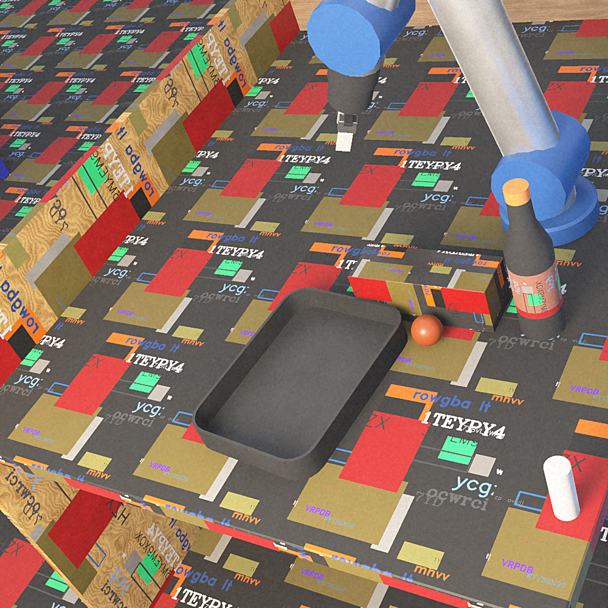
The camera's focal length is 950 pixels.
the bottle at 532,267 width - 2.3 in
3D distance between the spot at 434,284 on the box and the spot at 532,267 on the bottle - 6 in
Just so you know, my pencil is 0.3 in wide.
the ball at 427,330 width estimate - 1.6 in
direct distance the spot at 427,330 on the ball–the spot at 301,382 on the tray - 7.4 in
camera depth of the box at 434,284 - 49.4 in
